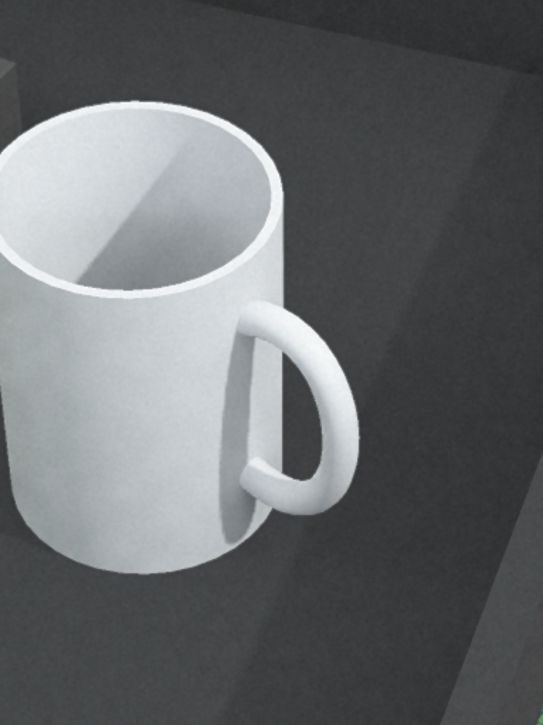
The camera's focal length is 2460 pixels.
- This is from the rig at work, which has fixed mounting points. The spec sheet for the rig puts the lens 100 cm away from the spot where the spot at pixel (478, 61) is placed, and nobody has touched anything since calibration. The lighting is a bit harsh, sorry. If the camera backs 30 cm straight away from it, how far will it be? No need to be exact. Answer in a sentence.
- That would be 130 cm.
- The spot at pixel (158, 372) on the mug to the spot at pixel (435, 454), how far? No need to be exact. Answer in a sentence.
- The vector from the spot at pixel (158, 372) on the mug to the spot at pixel (435, 454) has a length of 14 cm.
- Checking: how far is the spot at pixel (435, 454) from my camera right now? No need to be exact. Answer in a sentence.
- Seen from the camera, the spot at pixel (435, 454) lies at a depth of 84 cm.
